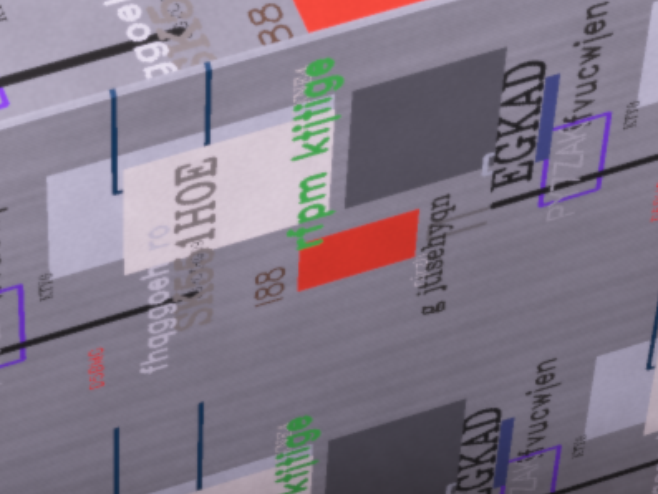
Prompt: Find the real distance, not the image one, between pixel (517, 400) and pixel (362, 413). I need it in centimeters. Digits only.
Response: 2.8

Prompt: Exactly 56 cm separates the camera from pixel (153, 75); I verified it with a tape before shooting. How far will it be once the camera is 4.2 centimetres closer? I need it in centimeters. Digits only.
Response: 51.8

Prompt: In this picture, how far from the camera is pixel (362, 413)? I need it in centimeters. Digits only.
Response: 64.6

